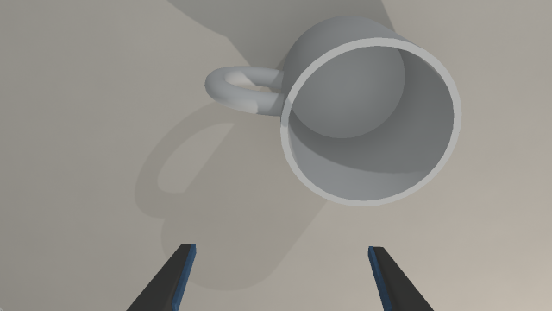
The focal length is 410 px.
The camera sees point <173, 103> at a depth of 0.243 meters.
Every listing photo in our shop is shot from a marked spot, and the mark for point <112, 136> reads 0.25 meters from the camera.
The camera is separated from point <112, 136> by 0.25 meters.
